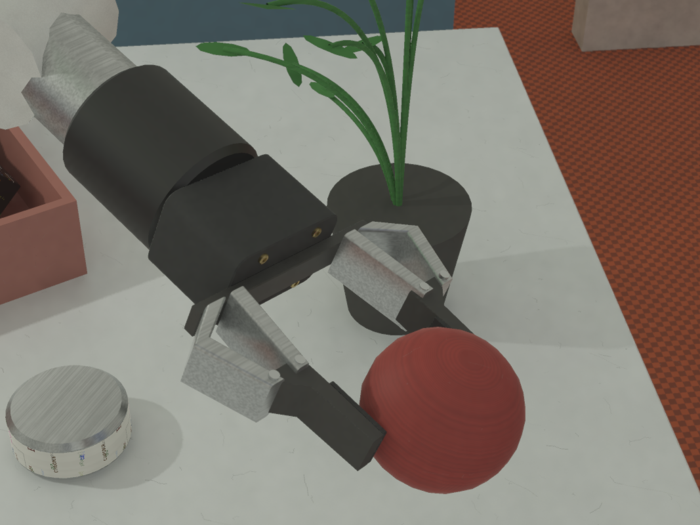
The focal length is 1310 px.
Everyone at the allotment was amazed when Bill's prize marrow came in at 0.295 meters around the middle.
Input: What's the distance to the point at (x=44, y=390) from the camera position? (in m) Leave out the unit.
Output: 0.926
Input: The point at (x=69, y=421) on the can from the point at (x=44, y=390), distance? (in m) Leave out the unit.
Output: 0.037
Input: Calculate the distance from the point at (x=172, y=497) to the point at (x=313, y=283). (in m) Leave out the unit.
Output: 0.248
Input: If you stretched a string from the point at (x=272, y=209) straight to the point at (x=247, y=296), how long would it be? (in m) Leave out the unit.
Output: 0.048
